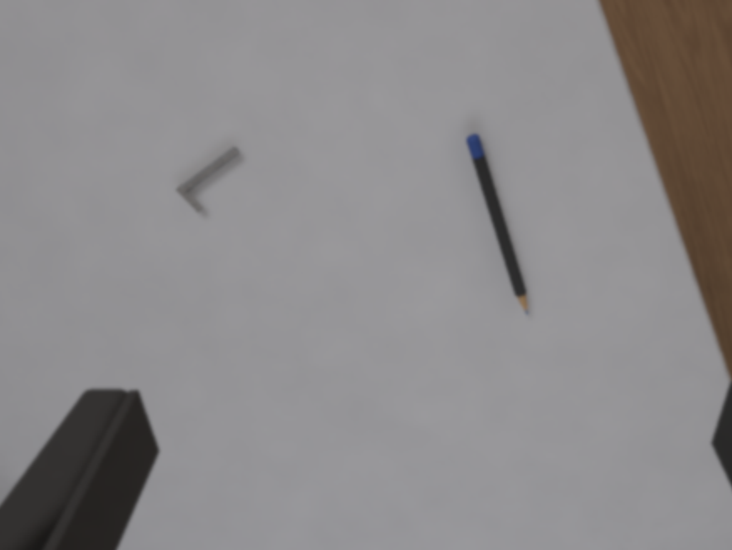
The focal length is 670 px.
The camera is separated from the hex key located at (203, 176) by 36.5 centimeters.
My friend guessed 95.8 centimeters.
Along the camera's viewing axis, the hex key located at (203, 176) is 36.5 centimeters out.
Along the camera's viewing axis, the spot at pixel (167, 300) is 41.3 centimeters out.
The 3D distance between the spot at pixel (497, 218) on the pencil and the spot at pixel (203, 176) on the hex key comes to 16 centimeters.
